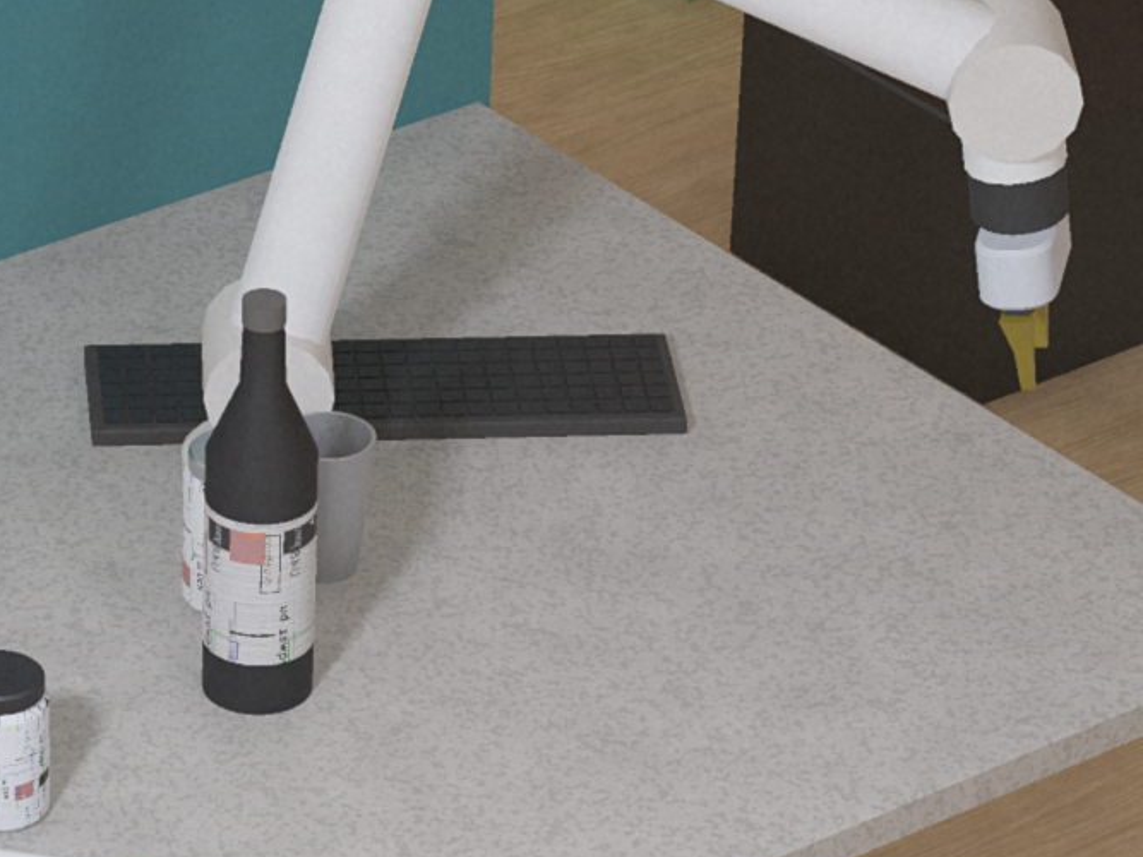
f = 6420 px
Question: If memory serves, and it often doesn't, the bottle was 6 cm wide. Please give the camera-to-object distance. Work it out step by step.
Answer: Actual size ≈ 7.4 cm
Opposite edges: (204, 500), (315, 502)
Size in pixels = √((315 − 204)² + (502 − 500)²) = 111 px
Depth = focal length × actual size ÷ size in pixels = 6420 × 7.4 ÷ 111 = 428.0 cm
